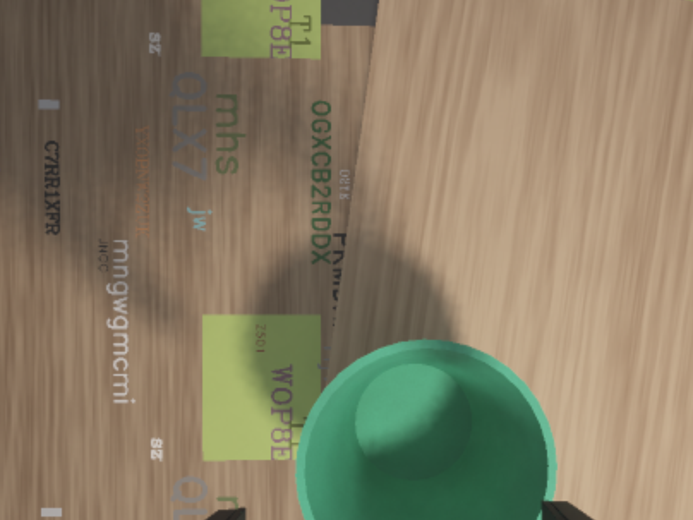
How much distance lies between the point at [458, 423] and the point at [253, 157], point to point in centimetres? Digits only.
15.9
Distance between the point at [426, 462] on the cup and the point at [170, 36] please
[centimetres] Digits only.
23.3
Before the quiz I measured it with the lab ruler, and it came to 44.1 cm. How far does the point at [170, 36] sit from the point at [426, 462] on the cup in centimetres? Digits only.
44.1
